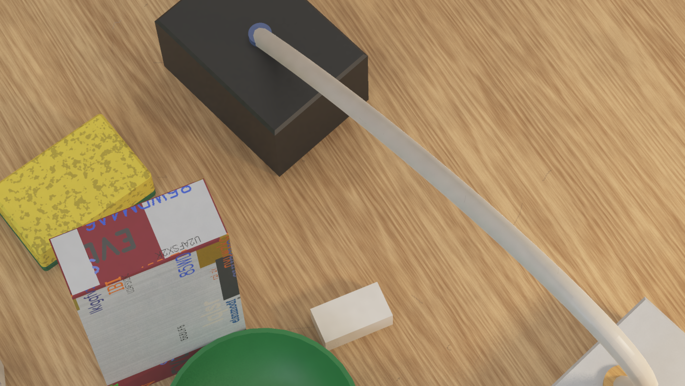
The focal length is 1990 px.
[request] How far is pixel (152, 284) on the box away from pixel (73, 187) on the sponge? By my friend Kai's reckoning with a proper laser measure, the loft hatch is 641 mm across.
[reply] 182 mm
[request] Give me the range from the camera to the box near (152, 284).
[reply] 1108 mm
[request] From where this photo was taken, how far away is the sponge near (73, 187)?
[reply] 1268 mm
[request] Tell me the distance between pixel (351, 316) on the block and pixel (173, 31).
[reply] 216 mm
